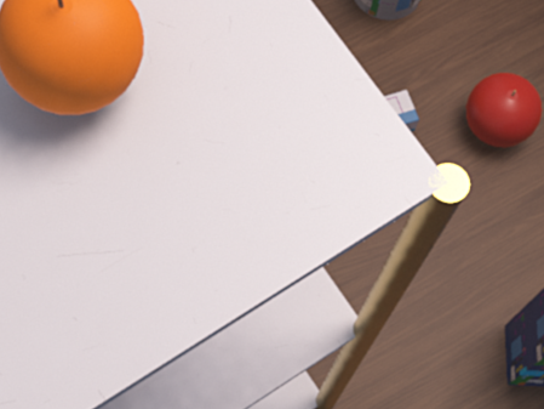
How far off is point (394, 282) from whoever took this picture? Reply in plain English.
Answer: It's roughly 69.8 centimetres from the lens.
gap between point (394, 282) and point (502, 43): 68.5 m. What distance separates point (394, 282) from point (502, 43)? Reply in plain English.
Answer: I think there's been a mix-up: it looks like 68.5 centimetres, not 68.5 m.
